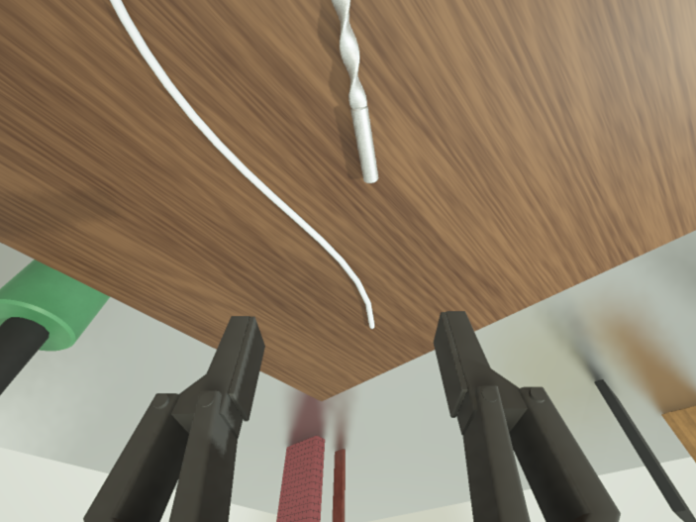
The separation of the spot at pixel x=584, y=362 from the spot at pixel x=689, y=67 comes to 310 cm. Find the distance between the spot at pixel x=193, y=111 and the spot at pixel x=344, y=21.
16 cm

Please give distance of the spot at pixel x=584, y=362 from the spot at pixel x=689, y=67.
Based on your figure, 310 cm.

